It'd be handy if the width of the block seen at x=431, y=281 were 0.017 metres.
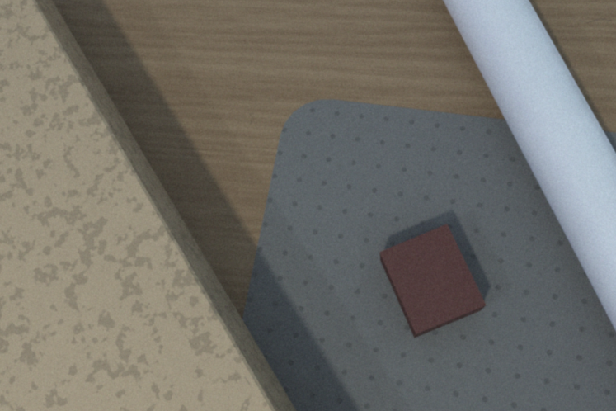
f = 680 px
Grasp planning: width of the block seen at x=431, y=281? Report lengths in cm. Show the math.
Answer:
Distance ≈ 21.7 cm
Edges: (396, 296), (466, 265)
Span in the image = sqrt((466 - 396)^2 + (296 - 265)^2) = 77 px
Actual span = distance * span in the image / focal length = 21.7 * 77 / 680 = 2.5 cm
